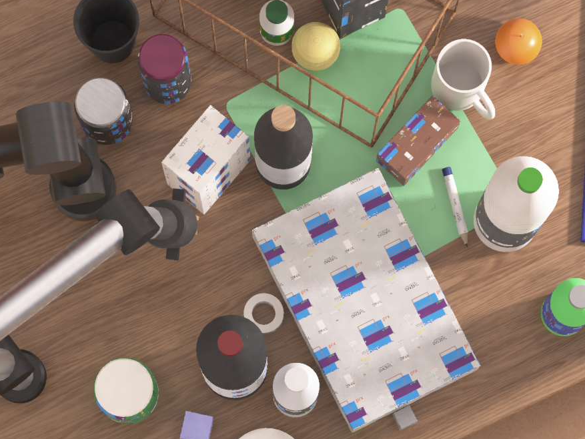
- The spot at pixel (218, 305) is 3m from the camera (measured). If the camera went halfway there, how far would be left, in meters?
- 1.5m
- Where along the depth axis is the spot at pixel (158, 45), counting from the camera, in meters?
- About 2.91m
